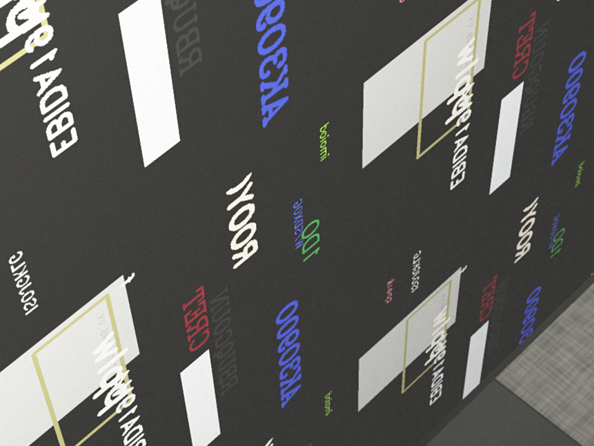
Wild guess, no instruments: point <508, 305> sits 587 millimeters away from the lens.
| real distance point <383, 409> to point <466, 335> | 46 millimeters |
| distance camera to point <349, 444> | 512 millimeters |
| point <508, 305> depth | 556 millimeters |
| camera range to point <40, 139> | 281 millimeters |
